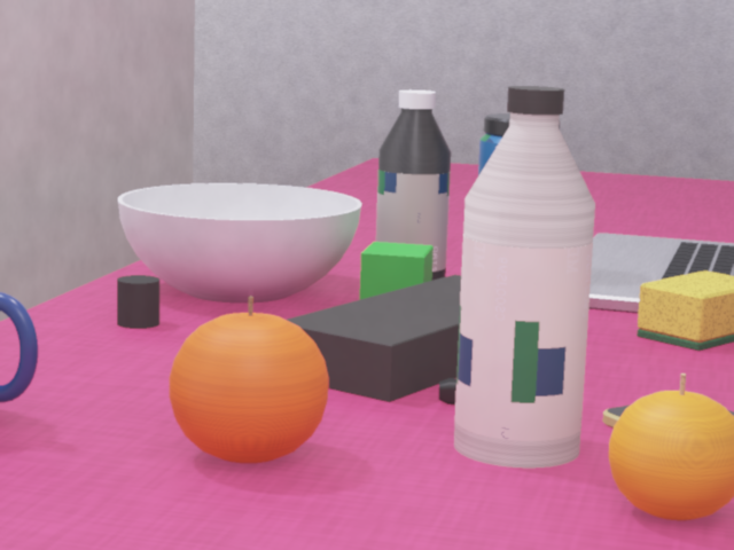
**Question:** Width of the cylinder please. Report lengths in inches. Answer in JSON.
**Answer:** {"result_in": 1.2}

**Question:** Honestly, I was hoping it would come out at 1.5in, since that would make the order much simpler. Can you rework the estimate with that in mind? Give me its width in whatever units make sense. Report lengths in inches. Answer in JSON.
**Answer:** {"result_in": 1.2}

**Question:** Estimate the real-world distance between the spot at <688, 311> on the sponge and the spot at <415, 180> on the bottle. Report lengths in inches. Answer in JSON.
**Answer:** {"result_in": 10.5}

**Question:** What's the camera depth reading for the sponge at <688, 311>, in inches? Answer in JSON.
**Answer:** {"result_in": 42.6}

